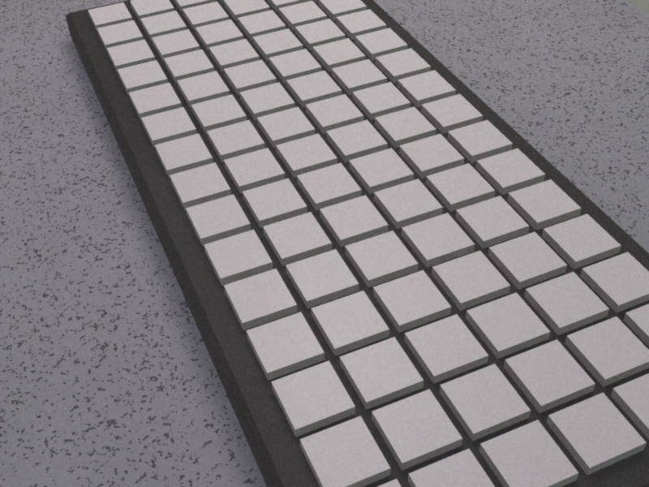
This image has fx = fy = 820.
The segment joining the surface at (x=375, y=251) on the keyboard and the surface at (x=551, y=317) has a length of 5.4 cm.
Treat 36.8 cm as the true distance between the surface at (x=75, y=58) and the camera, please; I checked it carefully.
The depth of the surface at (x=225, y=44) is 33.8 cm.
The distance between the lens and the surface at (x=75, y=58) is 36.8 cm.
